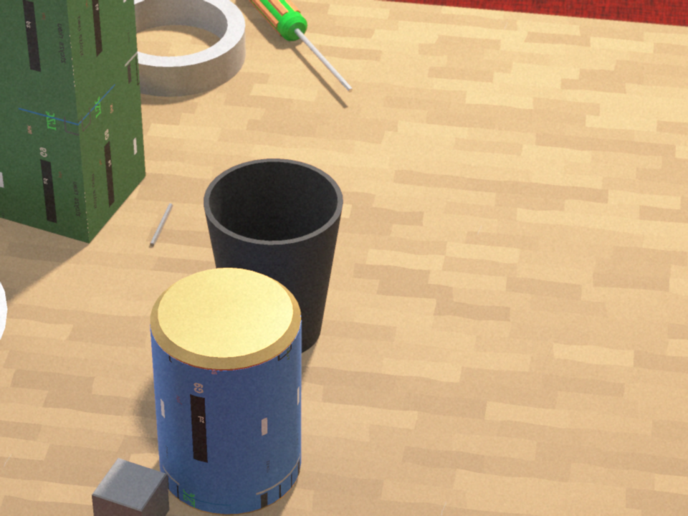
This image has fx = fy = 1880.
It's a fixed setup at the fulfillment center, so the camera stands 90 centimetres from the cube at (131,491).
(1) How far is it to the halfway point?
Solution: 45 centimetres
